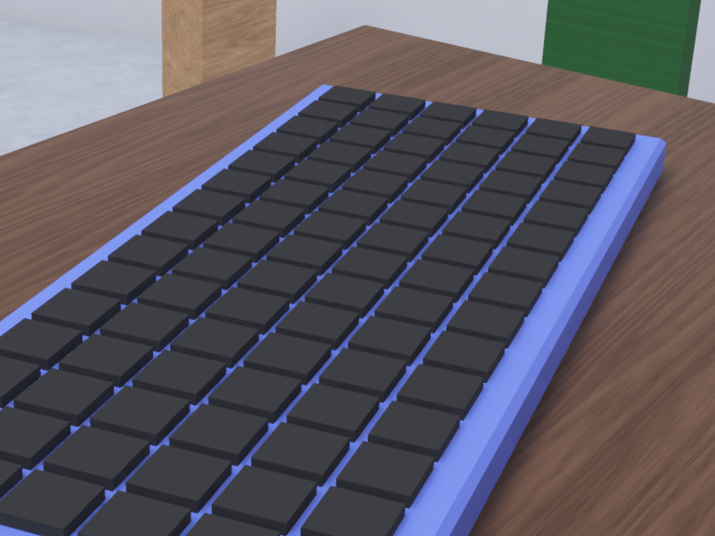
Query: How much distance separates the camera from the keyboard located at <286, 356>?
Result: 34.9cm.
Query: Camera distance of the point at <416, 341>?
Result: 35.9cm.
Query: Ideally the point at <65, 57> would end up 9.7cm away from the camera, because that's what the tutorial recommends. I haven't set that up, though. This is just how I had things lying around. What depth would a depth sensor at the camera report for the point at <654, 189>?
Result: 50.7cm.
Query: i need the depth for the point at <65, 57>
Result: 371cm.
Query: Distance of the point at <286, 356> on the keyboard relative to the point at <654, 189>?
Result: 20.3cm.
